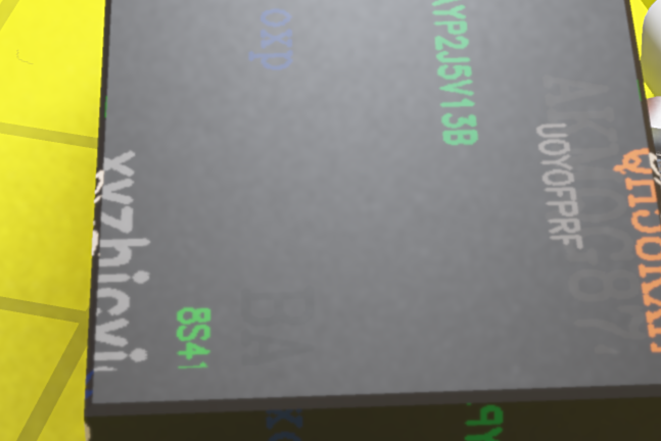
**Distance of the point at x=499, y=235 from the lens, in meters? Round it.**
The depth of the point at x=499, y=235 is 0.31 meters.

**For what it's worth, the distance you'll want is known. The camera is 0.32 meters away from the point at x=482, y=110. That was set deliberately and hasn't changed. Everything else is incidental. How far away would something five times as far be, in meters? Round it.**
Going by the figure you gave, it's 1.6 meters.

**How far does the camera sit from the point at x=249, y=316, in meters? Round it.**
Seen from the camera, the point at x=249, y=316 lies at a depth of 0.3 meters.

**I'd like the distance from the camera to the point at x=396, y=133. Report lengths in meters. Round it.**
Relative to the camera, the point at x=396, y=133 sits at a depth of 0.32 meters.

